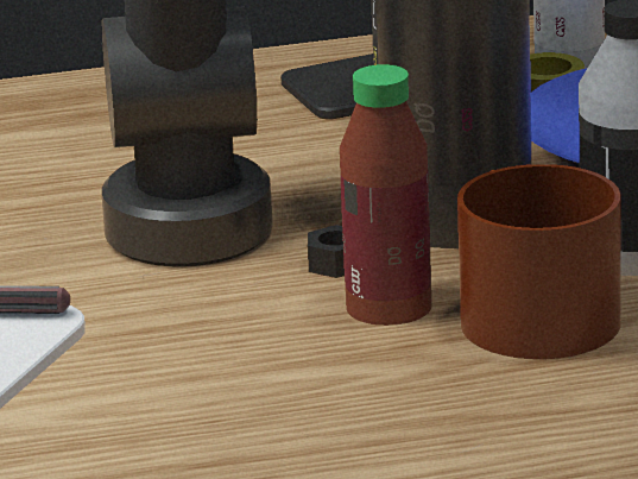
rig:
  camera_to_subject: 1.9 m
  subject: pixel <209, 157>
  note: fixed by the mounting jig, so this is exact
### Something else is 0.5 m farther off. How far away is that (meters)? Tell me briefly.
Going by the figure you gave, it's 2.4 m.

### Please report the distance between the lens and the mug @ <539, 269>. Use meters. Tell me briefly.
The mug @ <539, 269> sits 1.75 m from the camera.

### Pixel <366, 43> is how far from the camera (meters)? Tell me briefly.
The camera sees pixel <366, 43> at a depth of 2.22 m.

